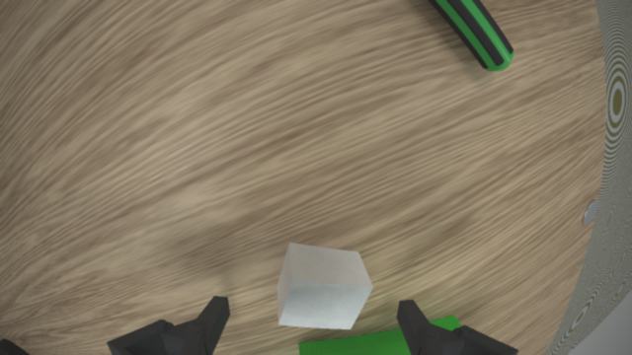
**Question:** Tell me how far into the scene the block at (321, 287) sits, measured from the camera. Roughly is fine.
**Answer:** Somewhere near 11 cm.

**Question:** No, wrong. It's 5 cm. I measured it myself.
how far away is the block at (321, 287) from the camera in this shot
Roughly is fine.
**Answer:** 5 cm, as you mentioned.

